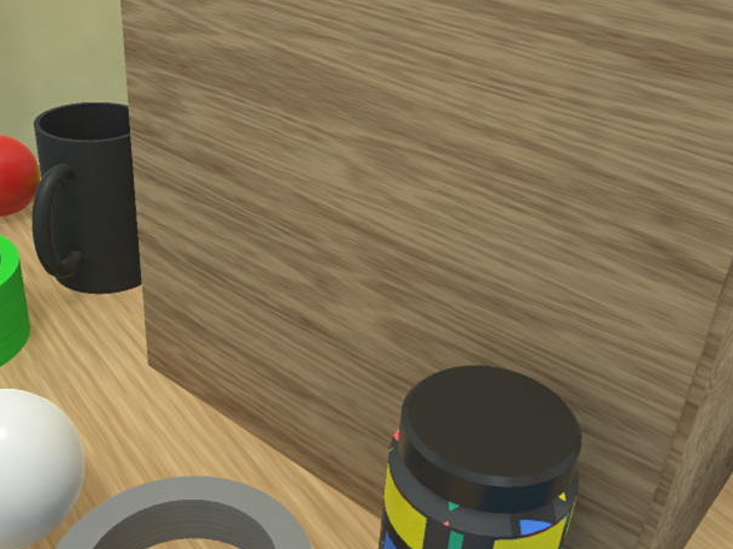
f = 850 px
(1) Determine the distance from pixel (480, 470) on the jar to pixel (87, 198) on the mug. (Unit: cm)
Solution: 33.9 centimeters
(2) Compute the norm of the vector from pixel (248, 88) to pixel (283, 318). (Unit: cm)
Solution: 10.4 centimeters
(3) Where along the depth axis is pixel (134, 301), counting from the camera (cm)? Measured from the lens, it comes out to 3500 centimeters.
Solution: Roughly 53.5 centimeters. The 3500 centimeters figure must have the wrong number or unit.
